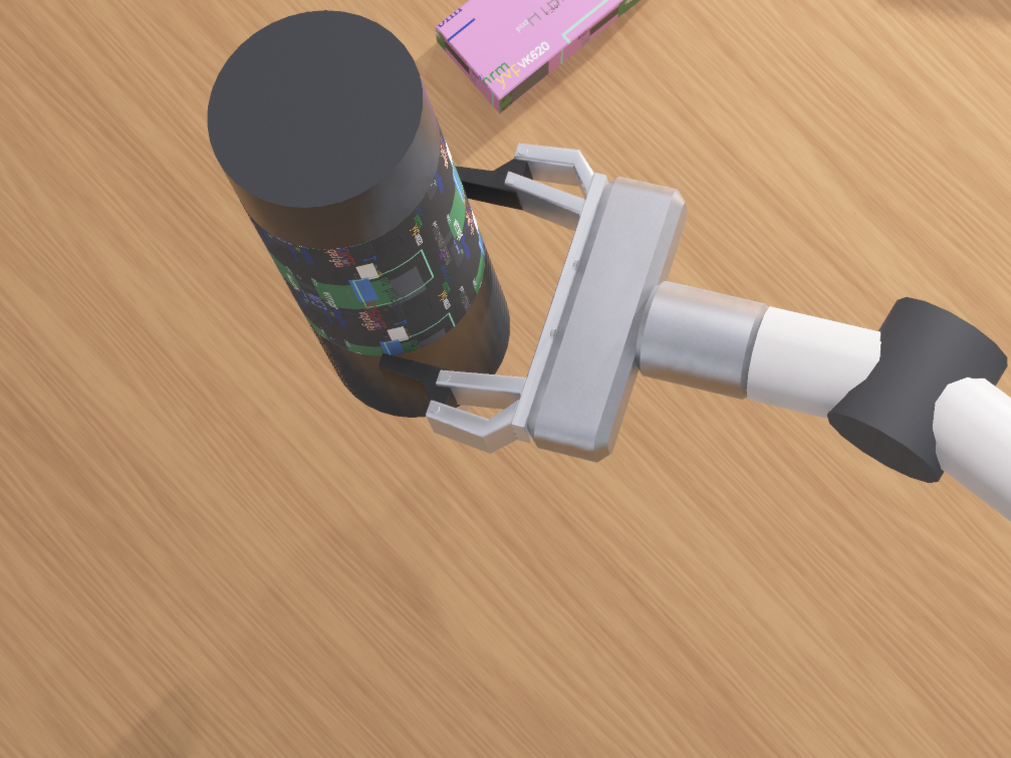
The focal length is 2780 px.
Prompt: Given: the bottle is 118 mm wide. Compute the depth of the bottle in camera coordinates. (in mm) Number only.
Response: 1510

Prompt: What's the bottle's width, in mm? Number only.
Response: 118

